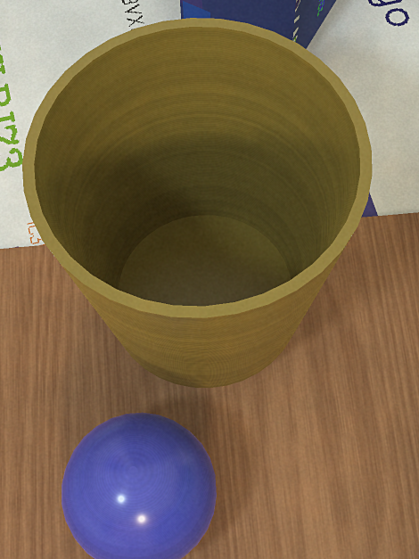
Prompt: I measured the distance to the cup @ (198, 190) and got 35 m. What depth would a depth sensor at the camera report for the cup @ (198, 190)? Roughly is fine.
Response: About 35 centimeters, going by the photo. Is 35 m a typo?

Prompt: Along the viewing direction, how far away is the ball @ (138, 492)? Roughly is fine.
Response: 28 centimeters

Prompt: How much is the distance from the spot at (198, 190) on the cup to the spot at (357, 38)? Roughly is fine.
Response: 10 centimeters

